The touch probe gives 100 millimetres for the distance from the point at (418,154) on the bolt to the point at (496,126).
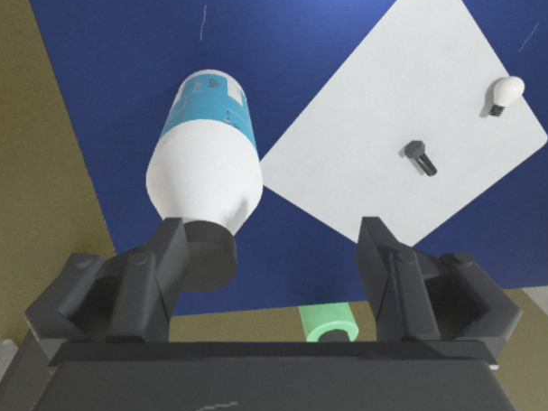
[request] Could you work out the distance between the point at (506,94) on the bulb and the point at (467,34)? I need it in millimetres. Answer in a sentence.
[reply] I get 71 millimetres.
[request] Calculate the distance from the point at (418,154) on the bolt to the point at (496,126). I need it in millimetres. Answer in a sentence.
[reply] It comes to 100 millimetres.
